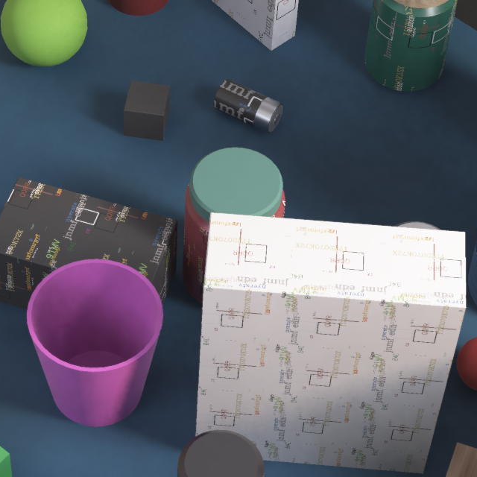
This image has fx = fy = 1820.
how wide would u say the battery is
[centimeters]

approx. 2.5 centimeters

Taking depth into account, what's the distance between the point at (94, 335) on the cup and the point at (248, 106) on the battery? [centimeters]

approx. 24.5 centimeters

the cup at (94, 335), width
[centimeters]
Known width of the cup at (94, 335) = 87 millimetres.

8.7 centimeters

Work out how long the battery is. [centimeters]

approx. 5.4 centimeters

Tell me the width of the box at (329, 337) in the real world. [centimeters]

approx. 15.7 centimeters

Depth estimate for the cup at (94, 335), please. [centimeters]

approx. 129.5 centimeters

